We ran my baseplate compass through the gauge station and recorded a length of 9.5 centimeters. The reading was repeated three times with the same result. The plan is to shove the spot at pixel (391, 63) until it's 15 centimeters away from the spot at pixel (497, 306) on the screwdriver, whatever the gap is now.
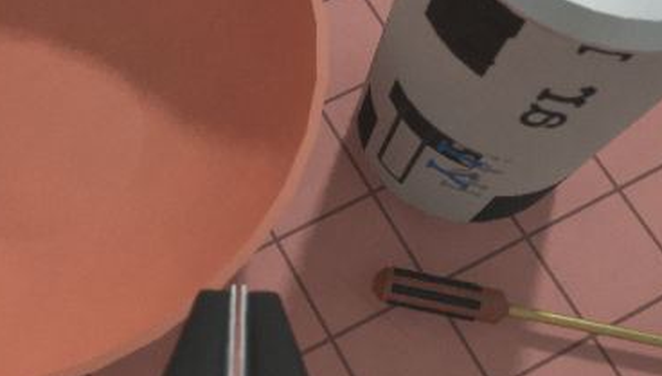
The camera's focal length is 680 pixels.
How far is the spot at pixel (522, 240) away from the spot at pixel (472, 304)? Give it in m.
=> roughly 0.036 meters
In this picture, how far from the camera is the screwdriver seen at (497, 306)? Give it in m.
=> Close to 0.22 meters.
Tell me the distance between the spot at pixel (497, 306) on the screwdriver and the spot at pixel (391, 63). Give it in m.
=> Roughly 0.083 meters.
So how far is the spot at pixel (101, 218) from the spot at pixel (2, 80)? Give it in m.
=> My estimate is 0.066 meters.
